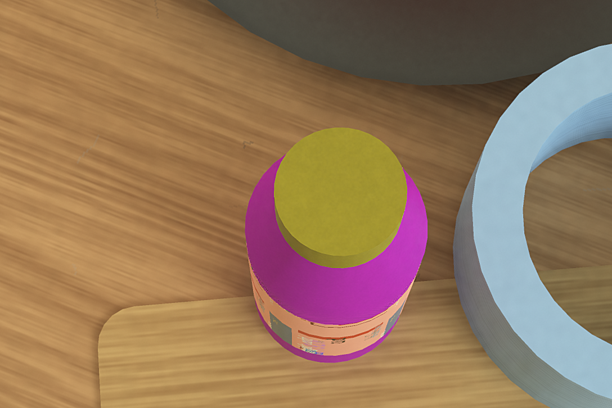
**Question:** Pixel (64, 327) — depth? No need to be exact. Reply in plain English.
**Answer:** The depth is 42 centimeters.

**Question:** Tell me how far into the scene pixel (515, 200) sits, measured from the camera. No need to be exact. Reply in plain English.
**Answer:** It's roughly 38 centimeters from the lens.

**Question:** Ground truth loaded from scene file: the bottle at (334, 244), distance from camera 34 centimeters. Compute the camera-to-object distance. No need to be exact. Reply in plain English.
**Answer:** 34 centimeters from the camera.

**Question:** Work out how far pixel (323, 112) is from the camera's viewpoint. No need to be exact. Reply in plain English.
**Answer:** 48 centimeters from the camera.

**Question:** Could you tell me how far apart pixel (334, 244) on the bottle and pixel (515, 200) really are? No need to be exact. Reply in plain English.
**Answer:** It comes to 9 centimeters.

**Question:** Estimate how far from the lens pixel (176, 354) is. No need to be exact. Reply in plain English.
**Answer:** 45 centimeters.

